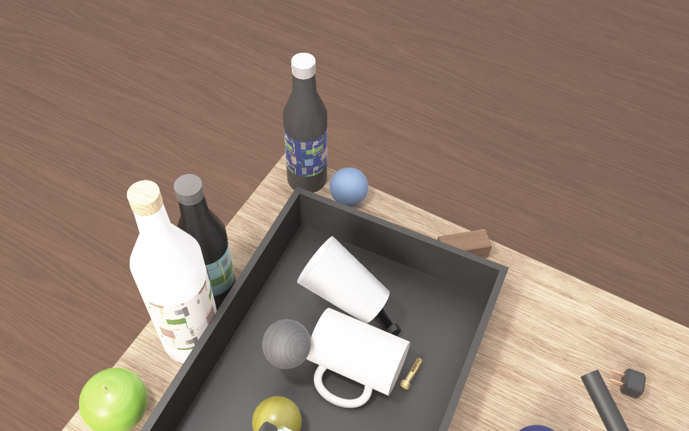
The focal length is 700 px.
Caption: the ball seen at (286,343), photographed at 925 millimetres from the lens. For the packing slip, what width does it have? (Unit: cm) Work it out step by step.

Distance from the camera ≈ 92.5 cm, as given
Opposite edges: (262, 344), (310, 344)
Apparent span = 310 − 262 = 48 px
True span = distance from the camera × apparent span ÷ focal length = 92.5 × 48 ÷ 700 = 6.3 cm
